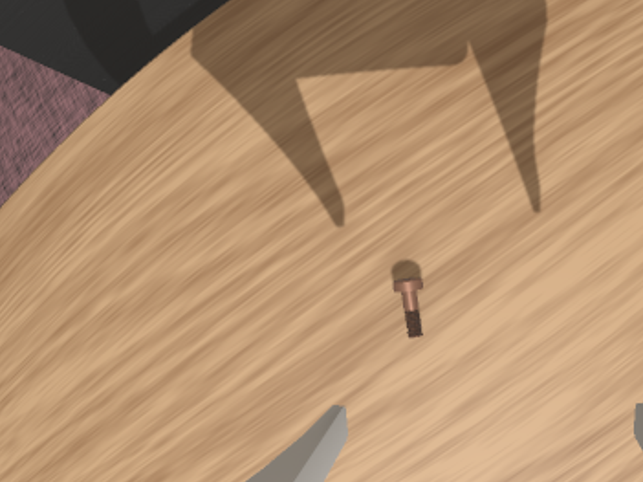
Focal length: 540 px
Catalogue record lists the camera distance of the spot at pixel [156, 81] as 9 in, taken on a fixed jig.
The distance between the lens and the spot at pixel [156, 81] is 9 in.
